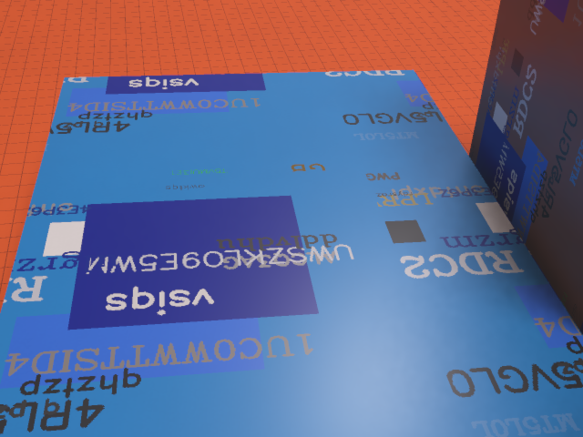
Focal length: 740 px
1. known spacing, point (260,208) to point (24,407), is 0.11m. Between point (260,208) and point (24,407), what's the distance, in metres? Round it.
0.11m
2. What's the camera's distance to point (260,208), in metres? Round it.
~0.27m
